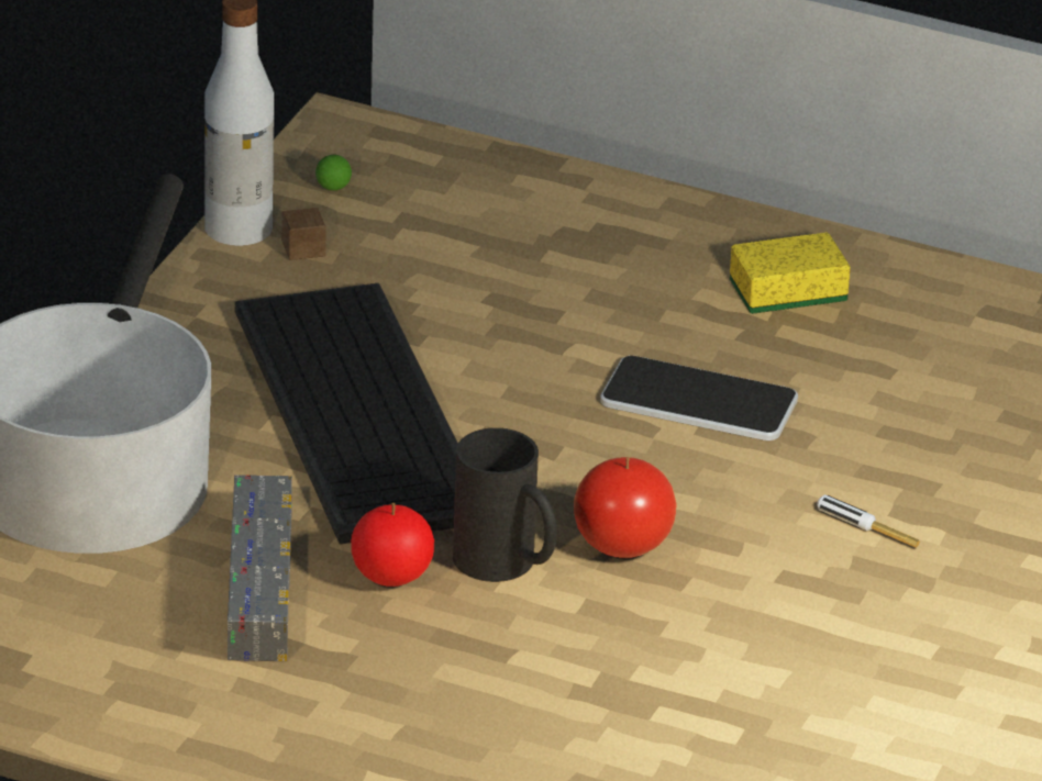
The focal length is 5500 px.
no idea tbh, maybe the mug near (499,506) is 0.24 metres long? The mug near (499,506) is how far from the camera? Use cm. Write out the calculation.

Physical size ≈ 12.4 cm
Edge pixels: (503, 581), (508, 428)
Size in the image = √((508 − 503)² + (581 − 428)²) = 153 px
Depth = focal length × physical size / size in the image = 5500 × 12.4 / 153 = 445.8 cm
